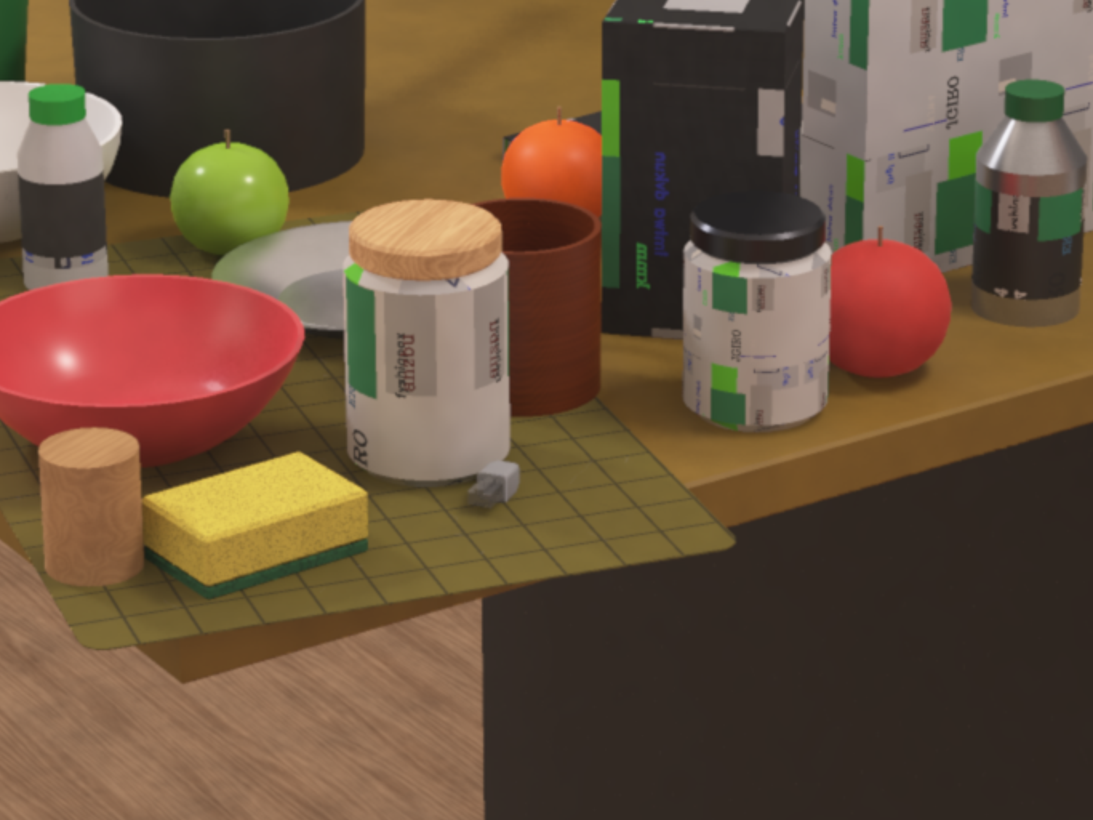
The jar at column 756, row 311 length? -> 0.12 meters
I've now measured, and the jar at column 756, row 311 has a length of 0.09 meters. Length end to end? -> 0.09 meters
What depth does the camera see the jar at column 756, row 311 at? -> 1.48 meters
